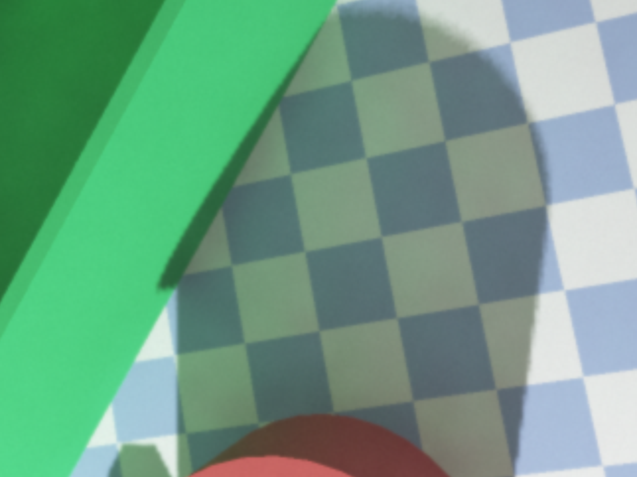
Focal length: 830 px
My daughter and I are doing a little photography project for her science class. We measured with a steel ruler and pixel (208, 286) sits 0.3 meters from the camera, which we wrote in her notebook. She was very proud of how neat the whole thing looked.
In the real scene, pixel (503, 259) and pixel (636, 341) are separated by 0.047 meters, point to point.
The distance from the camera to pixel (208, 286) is 0.3 meters.
